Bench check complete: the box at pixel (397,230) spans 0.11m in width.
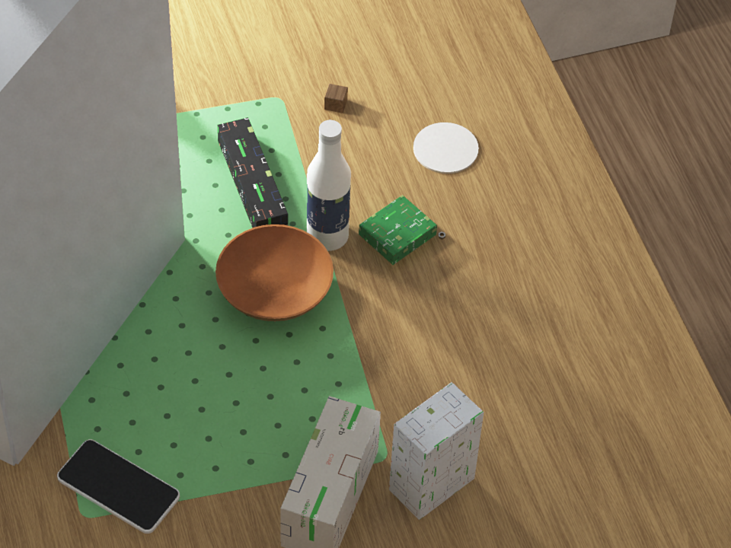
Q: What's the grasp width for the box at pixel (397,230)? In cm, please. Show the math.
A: Actual span ≈ 11.0 cm (from the question)
Answer: 11.0 cm
